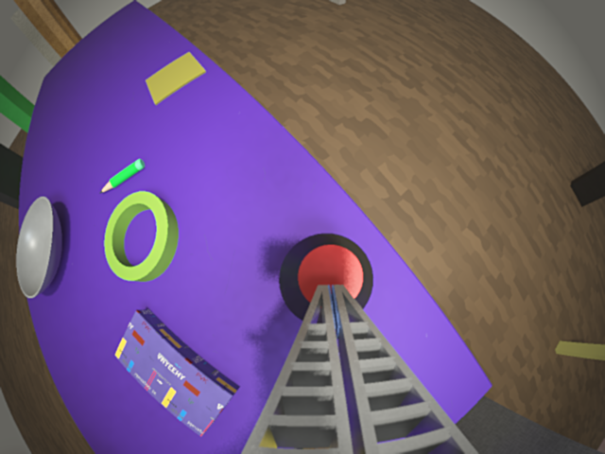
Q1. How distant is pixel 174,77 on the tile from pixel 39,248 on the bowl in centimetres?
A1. ~41.2 cm

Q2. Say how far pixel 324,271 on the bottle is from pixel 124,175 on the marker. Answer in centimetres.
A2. About 31.5 cm.

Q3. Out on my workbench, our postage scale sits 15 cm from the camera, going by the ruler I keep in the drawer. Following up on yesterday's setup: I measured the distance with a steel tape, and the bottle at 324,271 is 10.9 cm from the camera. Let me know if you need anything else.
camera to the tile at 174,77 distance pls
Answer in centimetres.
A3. 32.2 cm.

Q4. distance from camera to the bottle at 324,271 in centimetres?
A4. According to the information above, 10.9 cm.

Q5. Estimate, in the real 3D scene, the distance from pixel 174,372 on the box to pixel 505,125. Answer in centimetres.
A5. I get 208.1 cm.

